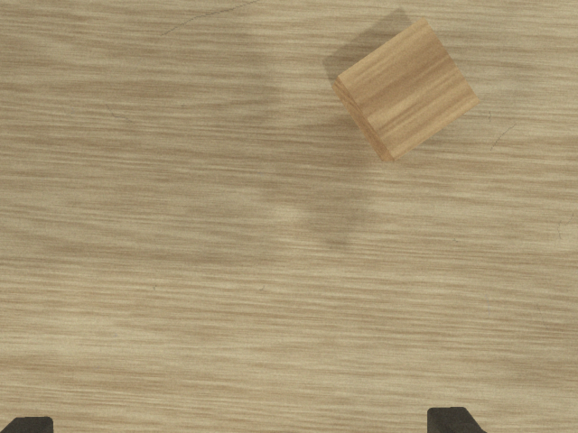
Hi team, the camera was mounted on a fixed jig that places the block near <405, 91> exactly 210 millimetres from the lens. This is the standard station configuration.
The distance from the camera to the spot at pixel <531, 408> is 248 millimetres.
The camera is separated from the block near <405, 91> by 210 millimetres.
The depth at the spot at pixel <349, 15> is 238 millimetres.
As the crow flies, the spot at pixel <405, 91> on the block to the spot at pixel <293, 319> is 87 millimetres.
